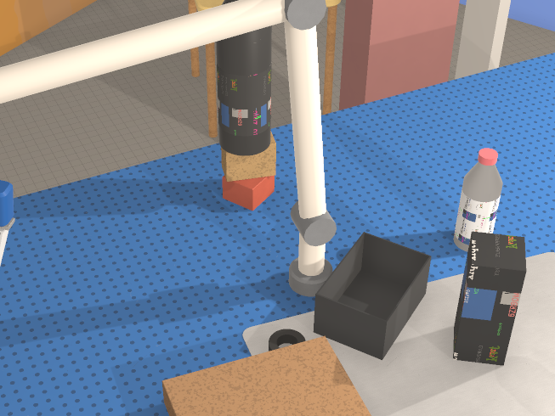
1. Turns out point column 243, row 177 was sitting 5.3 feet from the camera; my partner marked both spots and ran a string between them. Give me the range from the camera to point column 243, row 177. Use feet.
5.3 feet
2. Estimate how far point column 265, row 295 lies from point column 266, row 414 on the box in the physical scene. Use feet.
0.9 feet
